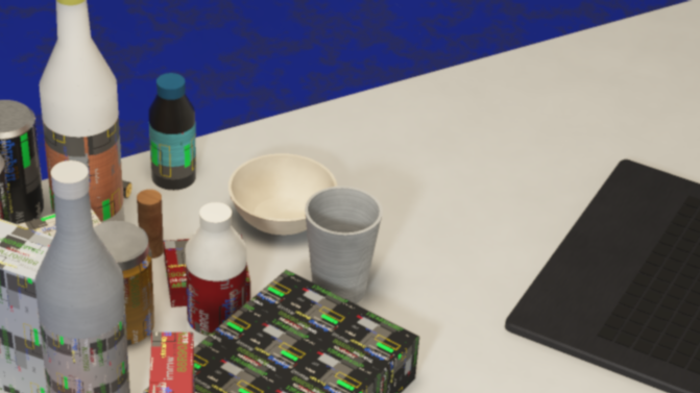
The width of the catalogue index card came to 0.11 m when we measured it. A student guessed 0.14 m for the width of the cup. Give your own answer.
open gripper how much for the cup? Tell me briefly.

The physical width of the cup comes out to 0.07 m.

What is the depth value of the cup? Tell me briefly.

Measured from the camera, the cup is 1.65 m away.

